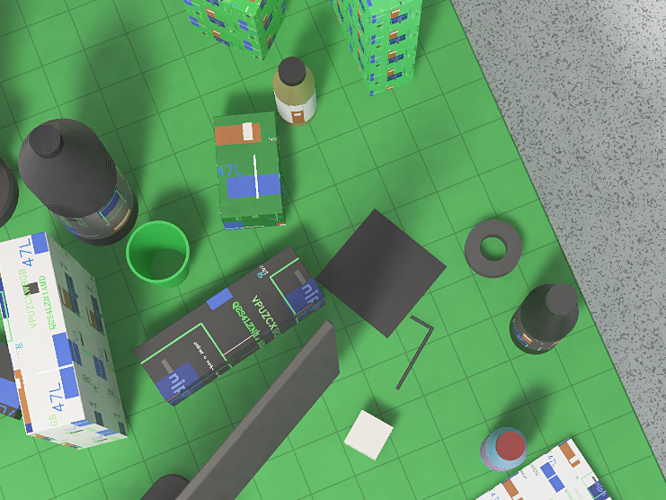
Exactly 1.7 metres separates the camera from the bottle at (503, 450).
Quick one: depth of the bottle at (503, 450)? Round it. 1.7 metres.
